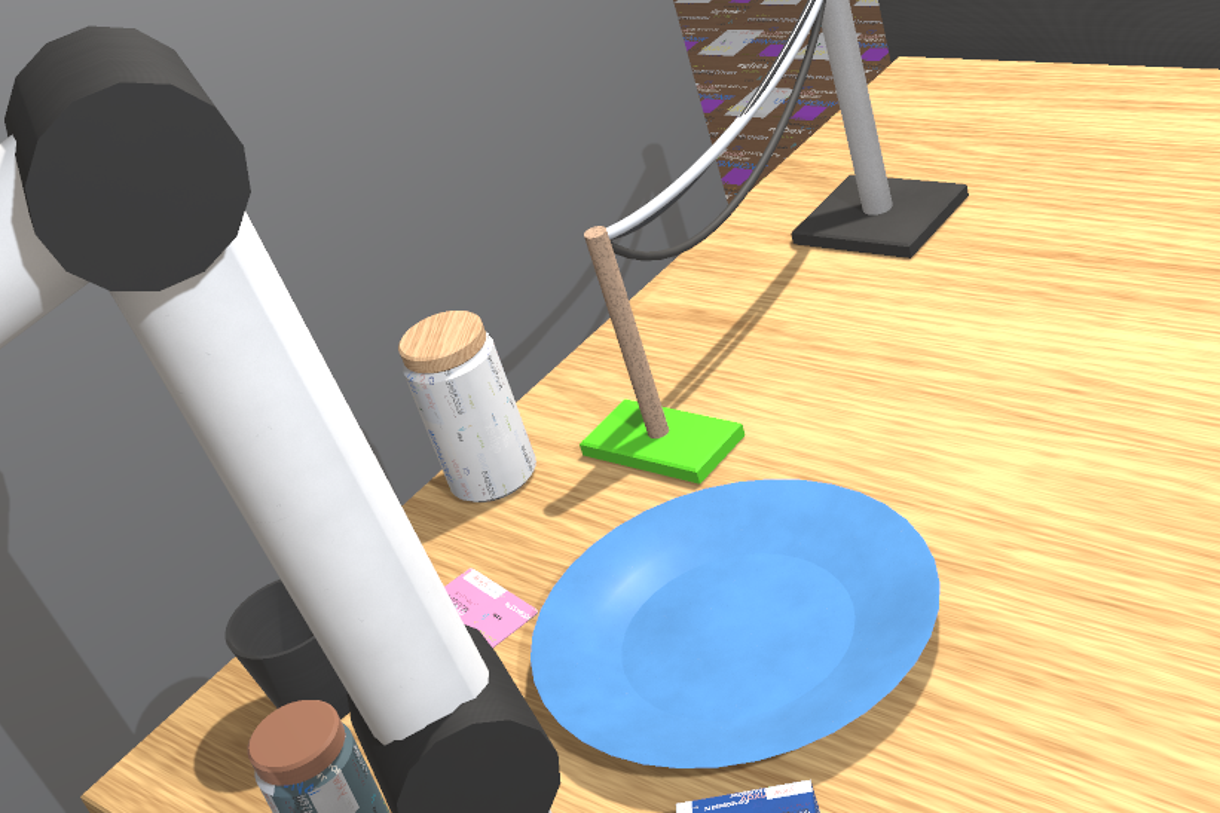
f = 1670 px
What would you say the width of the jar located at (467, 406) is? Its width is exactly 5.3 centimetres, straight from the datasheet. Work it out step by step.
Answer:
Real size = 5.3 cm (your figure)
No estimate is needed, so the answer is 5.3 cm.
